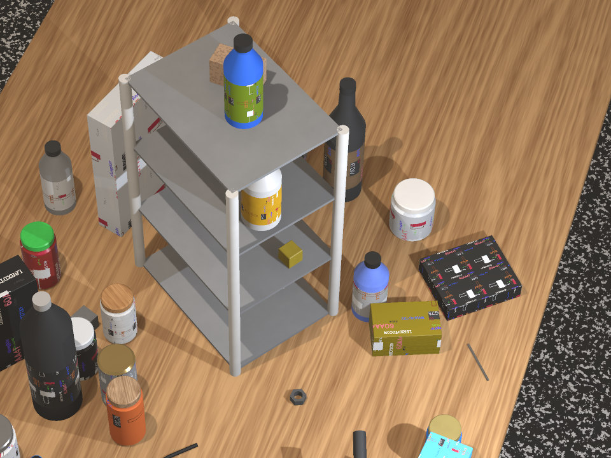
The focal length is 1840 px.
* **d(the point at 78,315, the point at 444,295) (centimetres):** 67
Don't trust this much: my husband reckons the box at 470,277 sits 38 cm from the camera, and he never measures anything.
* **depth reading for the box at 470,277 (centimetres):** 340
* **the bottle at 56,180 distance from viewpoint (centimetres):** 343
